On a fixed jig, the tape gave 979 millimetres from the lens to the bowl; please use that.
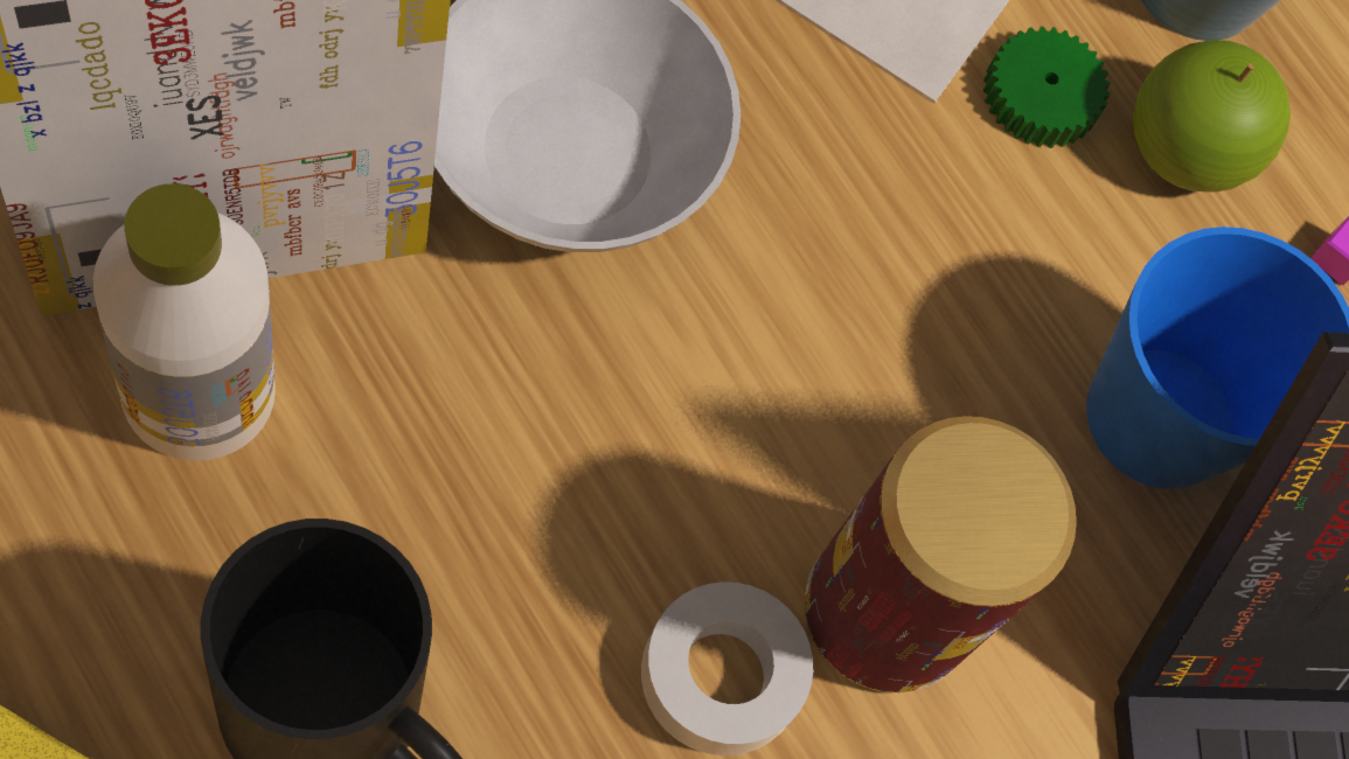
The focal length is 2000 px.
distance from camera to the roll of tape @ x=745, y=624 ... 883 millimetres
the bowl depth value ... 979 millimetres
